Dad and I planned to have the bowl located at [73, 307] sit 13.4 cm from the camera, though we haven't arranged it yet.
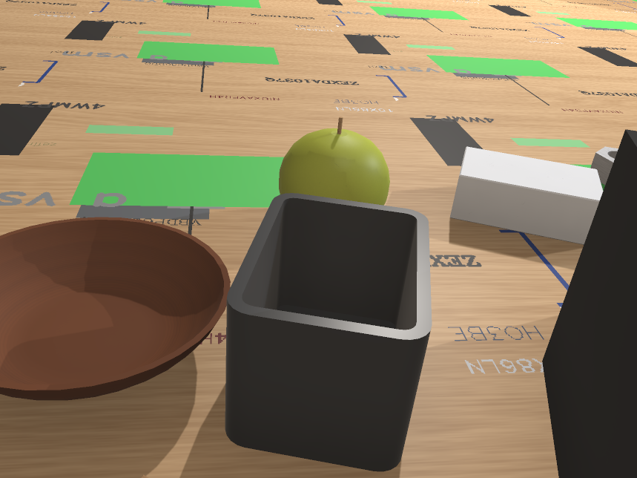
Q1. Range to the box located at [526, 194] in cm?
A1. 41 cm

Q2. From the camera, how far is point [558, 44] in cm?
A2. 102.1 cm

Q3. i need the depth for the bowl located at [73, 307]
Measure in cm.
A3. 30.2 cm

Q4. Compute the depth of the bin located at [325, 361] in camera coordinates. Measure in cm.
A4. 21.4 cm

